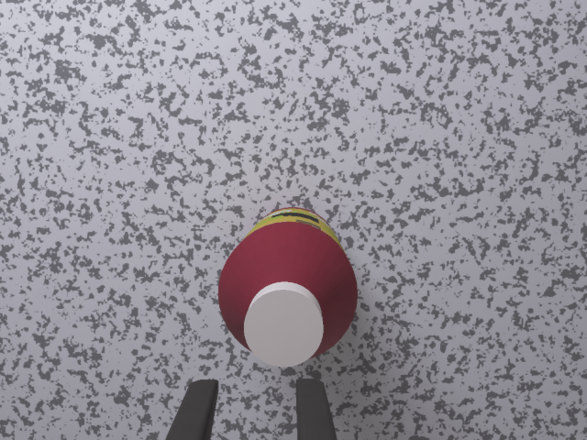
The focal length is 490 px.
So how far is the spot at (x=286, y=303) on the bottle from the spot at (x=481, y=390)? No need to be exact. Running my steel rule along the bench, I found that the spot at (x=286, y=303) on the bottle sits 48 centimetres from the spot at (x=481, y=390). Straight line: 48 centimetres.
